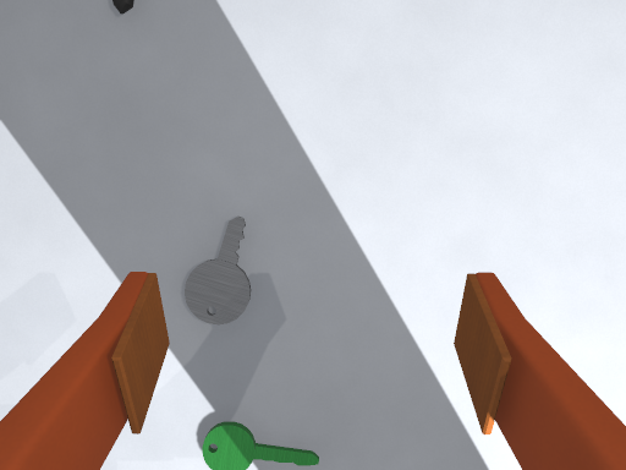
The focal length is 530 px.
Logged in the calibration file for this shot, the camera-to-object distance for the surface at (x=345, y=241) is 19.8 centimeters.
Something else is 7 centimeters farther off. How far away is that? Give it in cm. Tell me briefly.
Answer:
That would be 26.8 centimeters.
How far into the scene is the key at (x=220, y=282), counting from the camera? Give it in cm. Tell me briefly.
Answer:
Depth: 19.6 centimeters.
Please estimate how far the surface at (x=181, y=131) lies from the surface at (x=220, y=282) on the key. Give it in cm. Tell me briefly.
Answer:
Straight line: 5.7 centimeters.
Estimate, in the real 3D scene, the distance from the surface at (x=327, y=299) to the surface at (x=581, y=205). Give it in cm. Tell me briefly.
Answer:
10 centimeters
